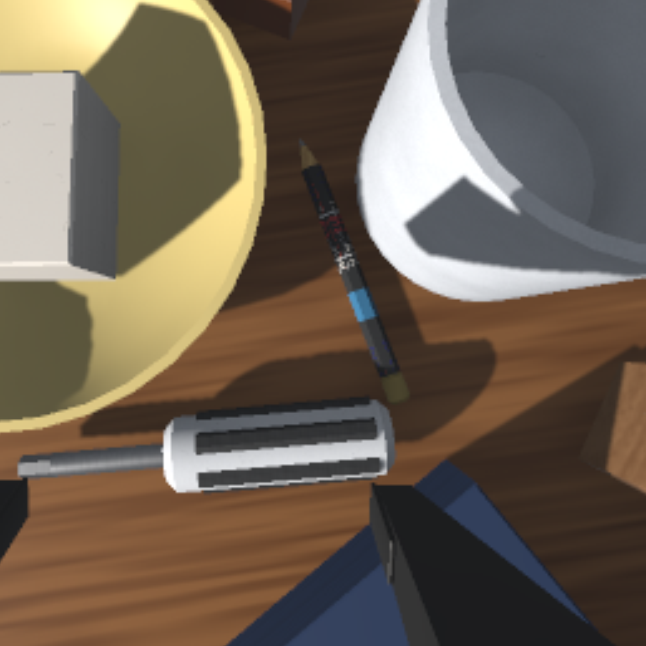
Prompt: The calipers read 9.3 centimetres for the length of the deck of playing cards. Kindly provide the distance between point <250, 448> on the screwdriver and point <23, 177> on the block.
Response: Around 9.7 centimetres.

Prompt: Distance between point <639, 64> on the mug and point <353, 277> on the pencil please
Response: Around 9.8 centimetres.

